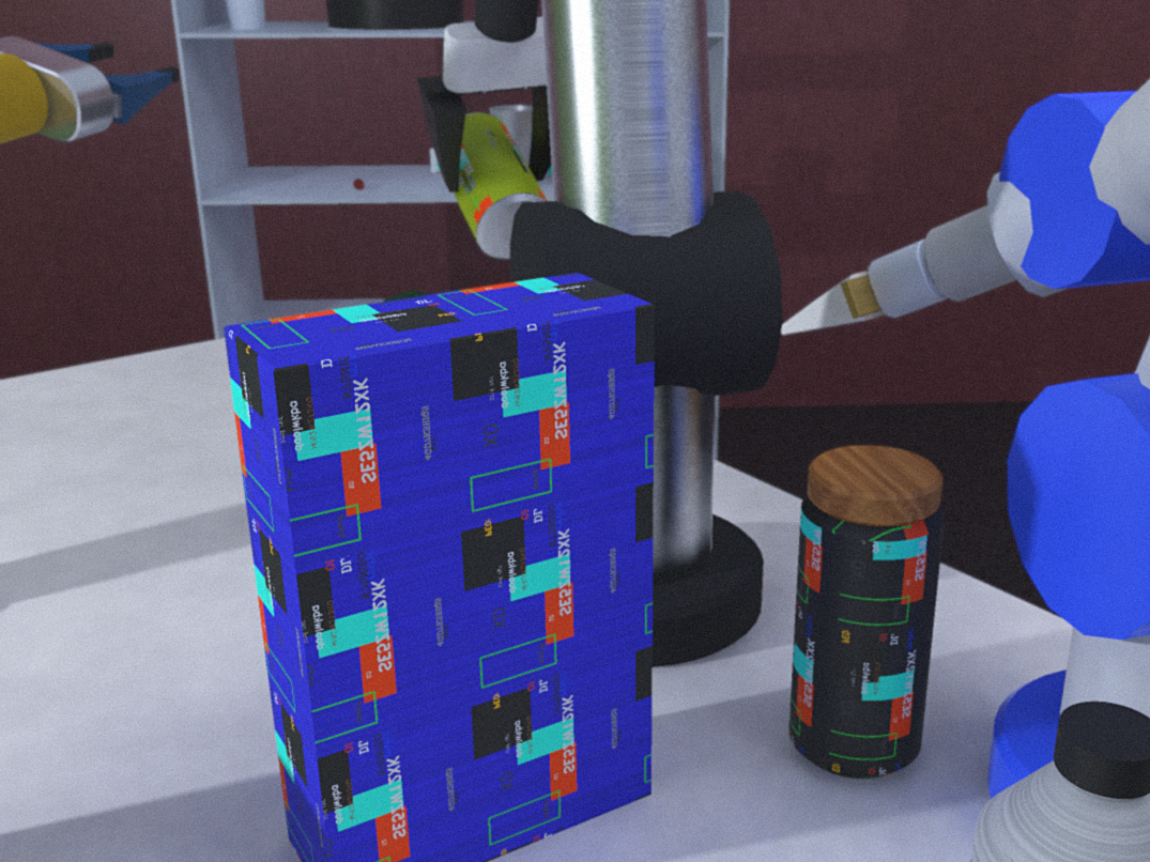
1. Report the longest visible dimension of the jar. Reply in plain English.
My estimate is 0.152 meters.
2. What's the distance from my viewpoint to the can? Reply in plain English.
I'd estimate 0.986 meters.
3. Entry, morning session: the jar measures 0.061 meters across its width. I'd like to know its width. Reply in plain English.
0.061 meters
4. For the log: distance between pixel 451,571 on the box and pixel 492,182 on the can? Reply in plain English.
Straight line: 0.586 meters.
